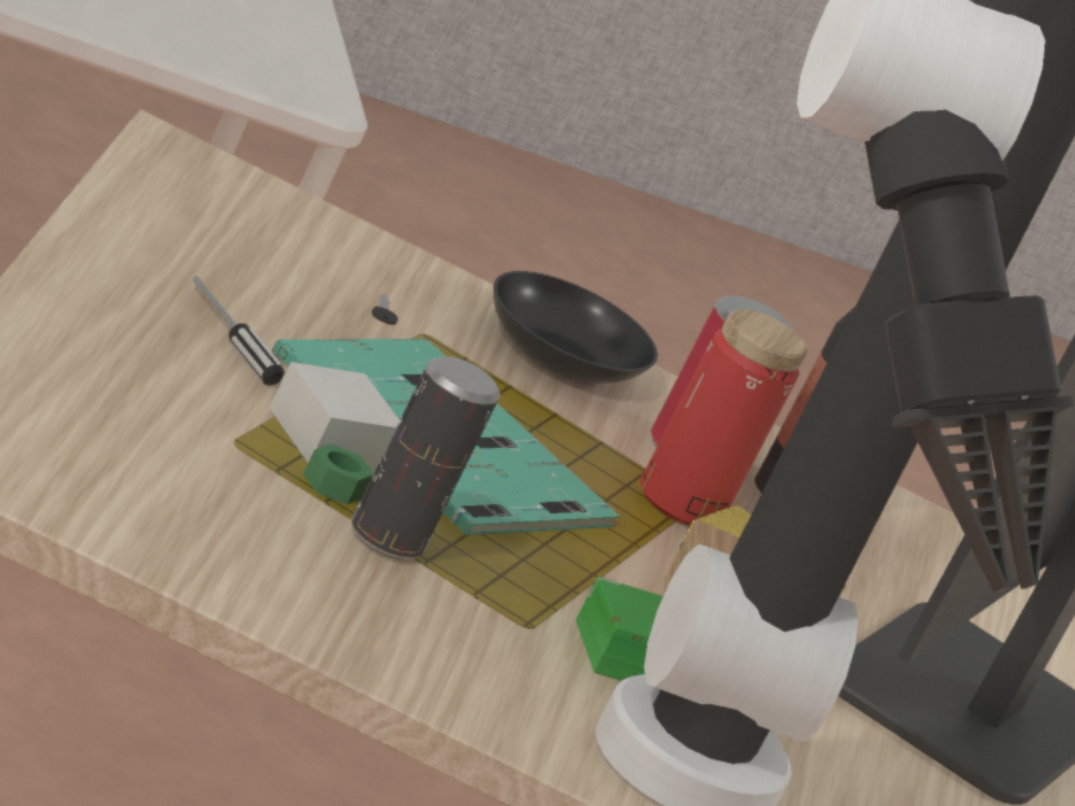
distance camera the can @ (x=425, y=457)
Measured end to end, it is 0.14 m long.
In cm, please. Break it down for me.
True size ≈ 14.0 cm, as given
Edge pixels: (378, 553), (471, 364)
Apparent size = sqrt((471 - 378)^2 + (553 - 364)^2) = 211 px
Focal length ≈ 4760 px
Depth = focal length * true size / apparent size = 4760 * 14.0 / 211 = 315.8 cm
